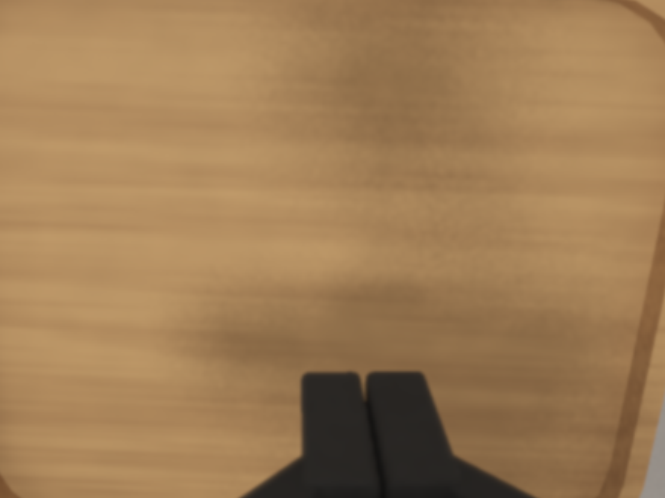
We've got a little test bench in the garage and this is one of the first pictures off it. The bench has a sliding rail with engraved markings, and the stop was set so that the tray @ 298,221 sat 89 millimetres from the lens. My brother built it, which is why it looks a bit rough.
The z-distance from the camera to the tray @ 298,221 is 89 millimetres.
